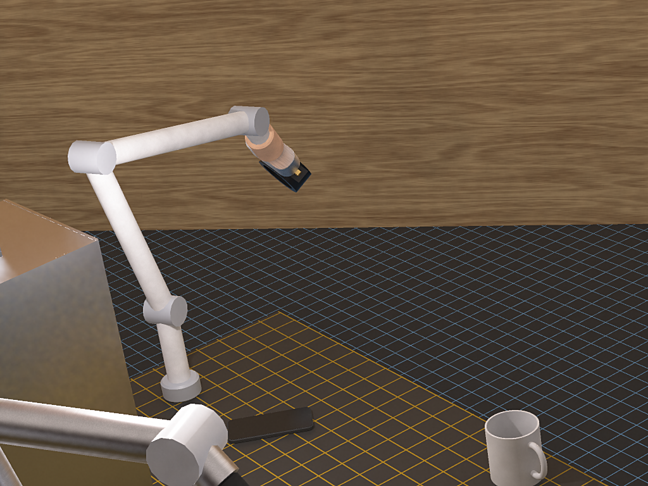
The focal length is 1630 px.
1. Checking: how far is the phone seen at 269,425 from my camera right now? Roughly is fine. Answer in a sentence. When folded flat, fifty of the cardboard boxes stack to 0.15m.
The distance from the camera to the phone seen at 269,425 is 2.9m.
